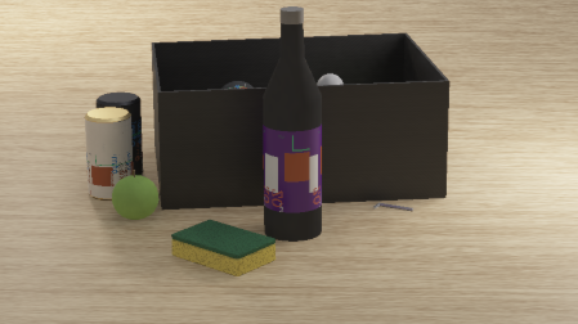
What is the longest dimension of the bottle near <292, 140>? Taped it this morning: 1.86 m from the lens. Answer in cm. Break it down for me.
Depth = 186.0 cm (your figure)
Endpoints: (292, 7), (292, 241)
Size in pixels = 241 − 7 = 234 px
Focal length ≈ 1450 px
Real size = depth × size in pixels ÷ focal length = 186.0 × 234 ÷ 1450 = 30.0 cm
